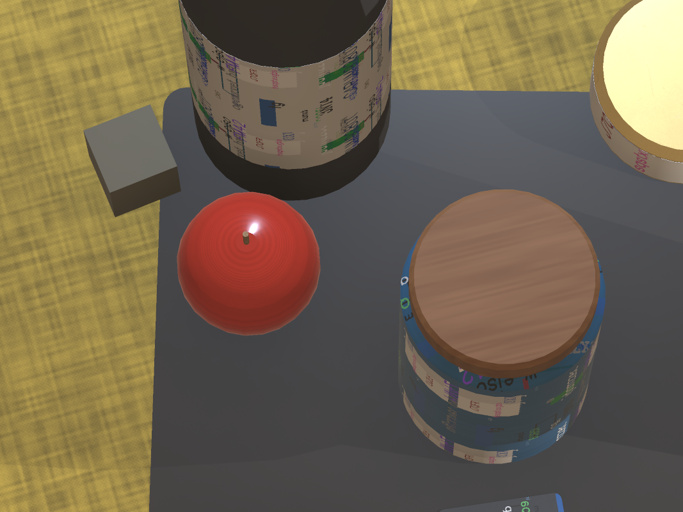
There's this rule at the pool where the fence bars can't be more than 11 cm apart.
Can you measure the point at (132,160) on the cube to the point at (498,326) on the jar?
21 cm

